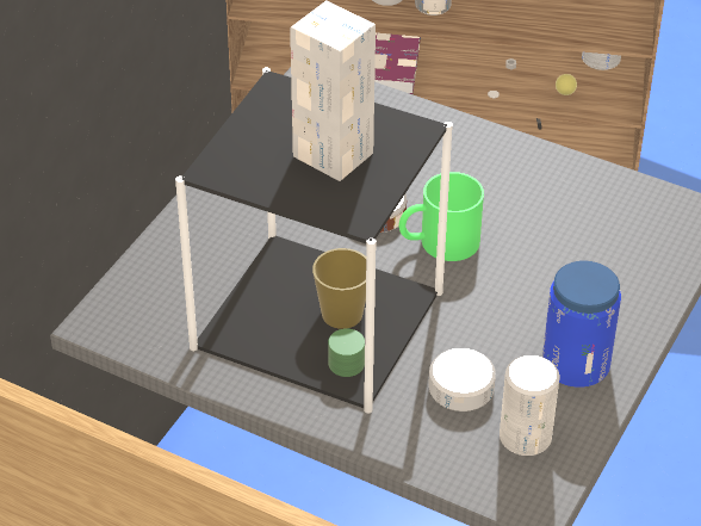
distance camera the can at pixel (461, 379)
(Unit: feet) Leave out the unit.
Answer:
7.6
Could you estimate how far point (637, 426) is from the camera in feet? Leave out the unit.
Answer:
10.7
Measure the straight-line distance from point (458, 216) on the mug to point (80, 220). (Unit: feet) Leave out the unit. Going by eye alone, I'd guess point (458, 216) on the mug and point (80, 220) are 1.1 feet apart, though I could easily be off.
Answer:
1.9
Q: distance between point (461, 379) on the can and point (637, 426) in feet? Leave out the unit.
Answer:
3.3
